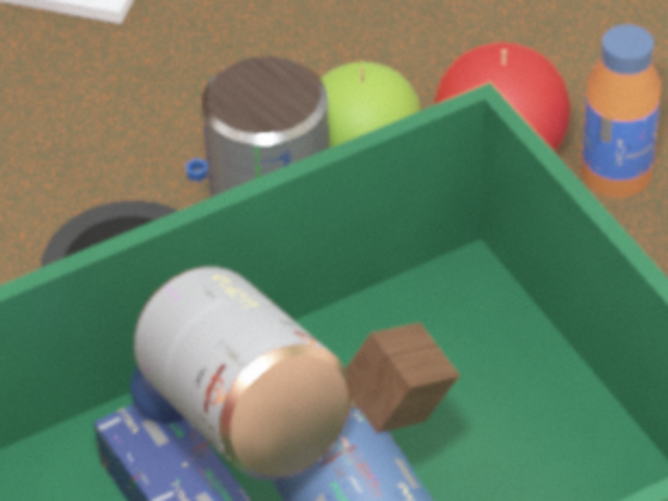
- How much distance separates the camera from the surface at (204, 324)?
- 4 feet
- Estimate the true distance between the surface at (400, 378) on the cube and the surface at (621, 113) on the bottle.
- 1 foot
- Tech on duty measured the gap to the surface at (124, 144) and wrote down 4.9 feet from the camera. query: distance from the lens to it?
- 4.9 feet
